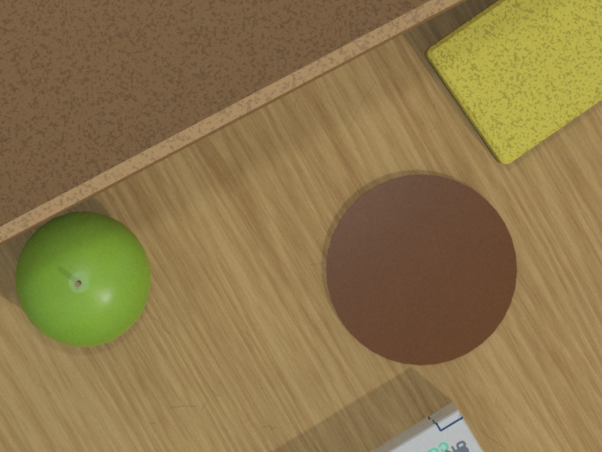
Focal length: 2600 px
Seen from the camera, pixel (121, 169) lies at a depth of 102.3 cm.
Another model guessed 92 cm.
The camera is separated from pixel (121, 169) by 102.3 cm.
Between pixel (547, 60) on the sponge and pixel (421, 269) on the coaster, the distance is 11.7 cm.
